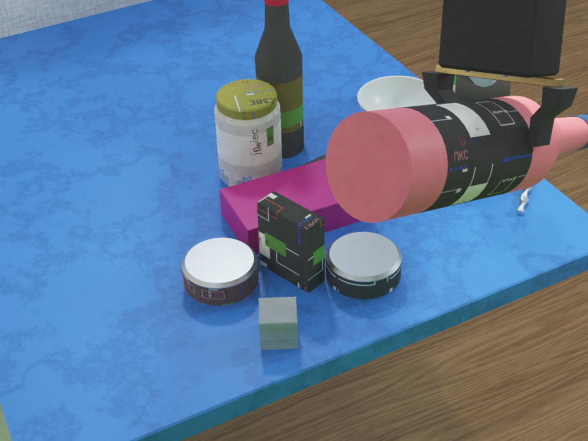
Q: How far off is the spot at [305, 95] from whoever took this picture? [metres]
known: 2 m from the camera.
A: 2 m
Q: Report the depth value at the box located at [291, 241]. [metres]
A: 1.516 m
